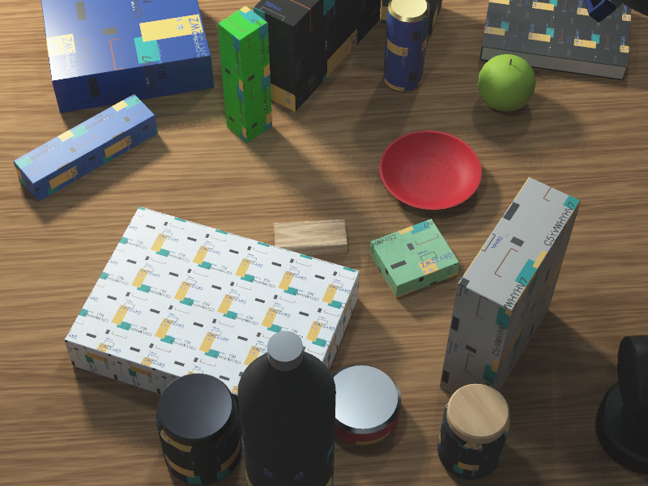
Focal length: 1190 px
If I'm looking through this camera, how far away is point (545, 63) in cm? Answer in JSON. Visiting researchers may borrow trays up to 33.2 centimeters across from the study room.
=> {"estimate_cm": 161.3}
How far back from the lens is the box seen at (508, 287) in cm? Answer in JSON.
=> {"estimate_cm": 116.1}
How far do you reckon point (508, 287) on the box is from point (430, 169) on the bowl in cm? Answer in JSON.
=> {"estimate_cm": 37.8}
